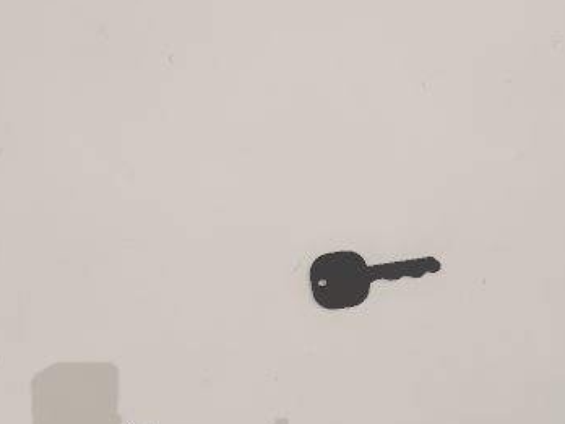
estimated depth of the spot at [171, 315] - 26 centimeters
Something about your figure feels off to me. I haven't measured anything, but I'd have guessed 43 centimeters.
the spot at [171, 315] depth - 26 centimeters
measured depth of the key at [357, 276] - 25 centimeters
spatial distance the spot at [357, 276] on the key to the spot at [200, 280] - 7 centimeters
